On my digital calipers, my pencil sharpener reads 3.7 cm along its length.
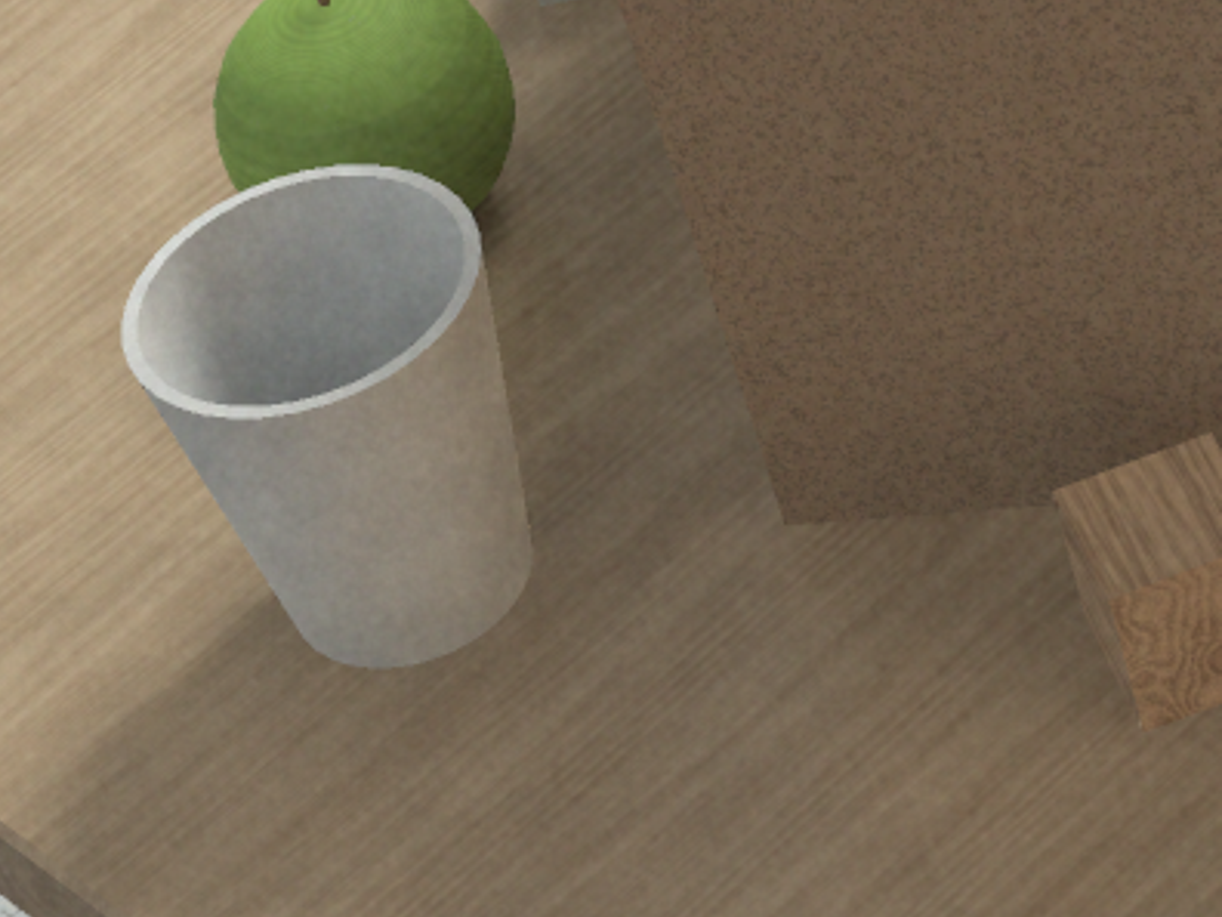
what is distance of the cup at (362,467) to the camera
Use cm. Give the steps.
True size ≈ 9.3 cm
Endpoints: (282, 178), (365, 665)
Size in the image = √((365 − 282)² + (665 − 178)²) = 494 px
Focal length ≈ 4900 px
Depth = focal length × true size / size in the image = 4900 × 9.3 / 494 = 92.2 cm
